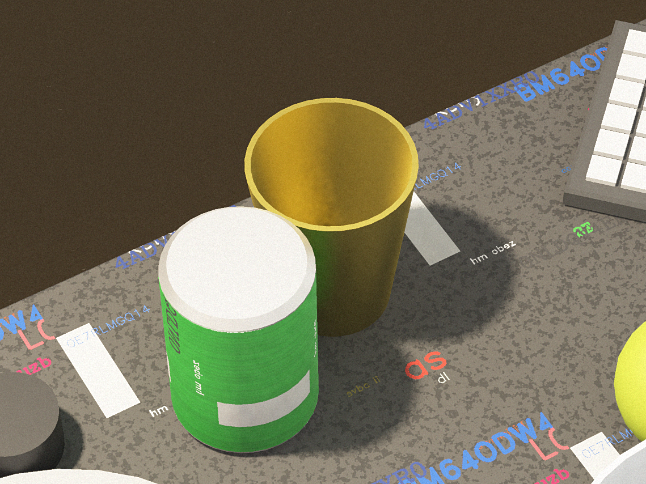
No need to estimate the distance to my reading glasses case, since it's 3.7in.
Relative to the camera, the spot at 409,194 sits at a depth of 46.5in.
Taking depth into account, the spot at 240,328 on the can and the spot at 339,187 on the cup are 6.1in apart.
